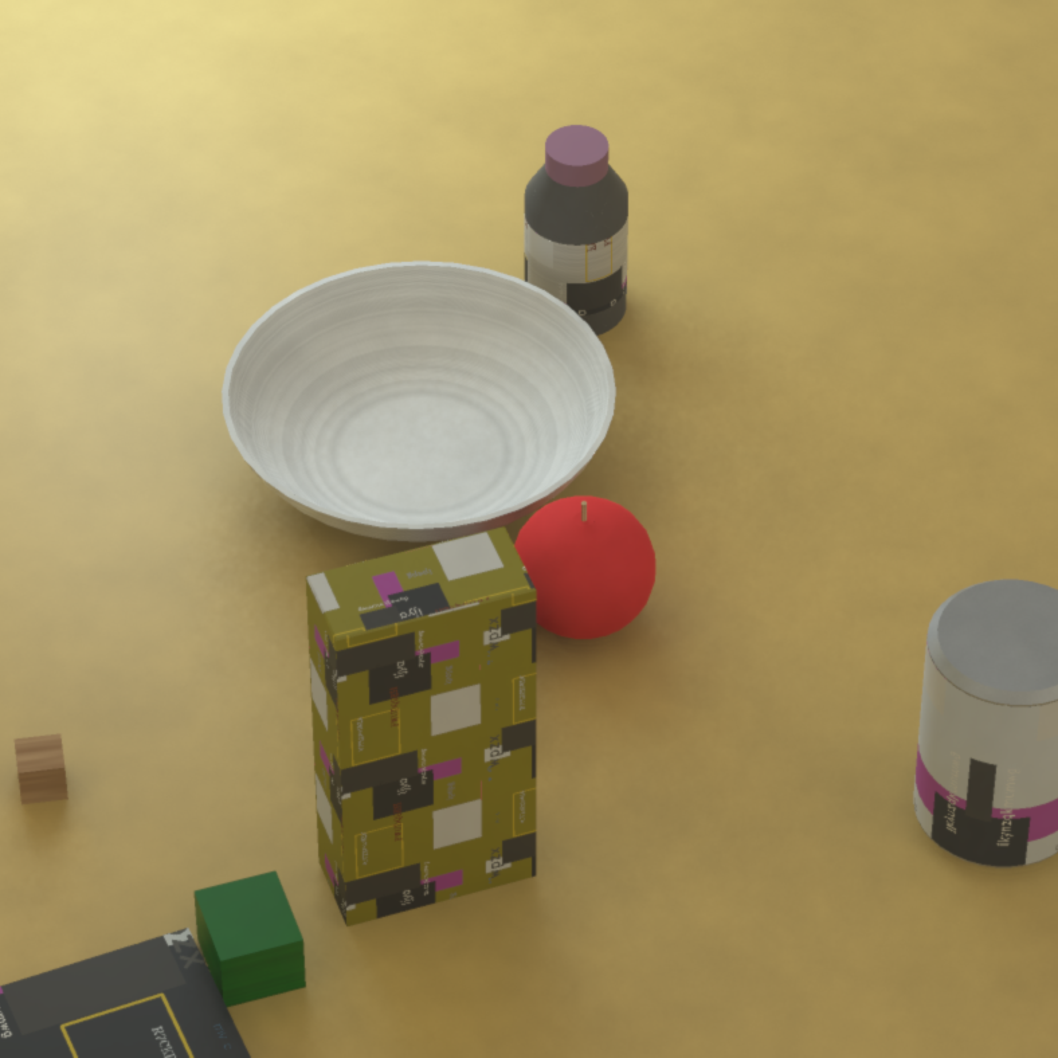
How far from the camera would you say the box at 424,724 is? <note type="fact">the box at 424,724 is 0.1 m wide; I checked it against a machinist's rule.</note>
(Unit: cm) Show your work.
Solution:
Actual size ≈ 10.0 cm (from the question)
Edge pixels: (314, 731), (536, 721)
Apparent size = √((536 − 314)² + (731 − 721)²) = 222 px
Focal length ≈ 4780 px
Depth = focal length × actual size / apparent size = 4780 × 10.0 / 222 = 215.3 cm
